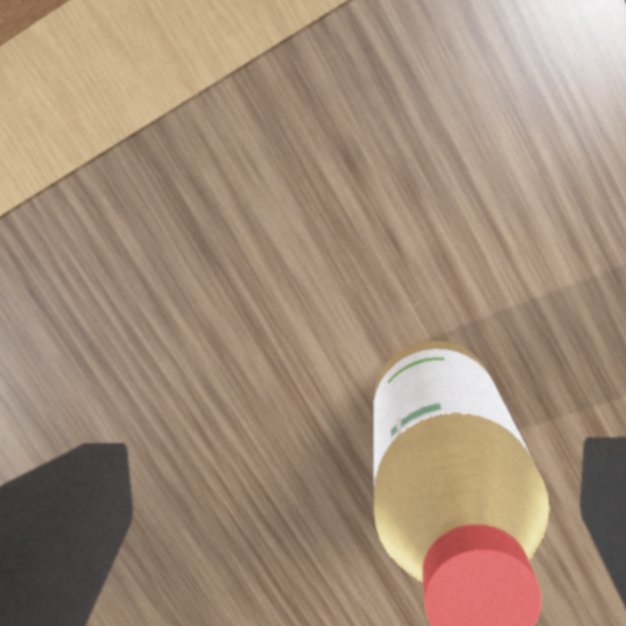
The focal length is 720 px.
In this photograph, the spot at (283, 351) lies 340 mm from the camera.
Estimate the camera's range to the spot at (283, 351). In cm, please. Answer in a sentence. The camera sees the spot at (283, 351) at a depth of 34 cm.
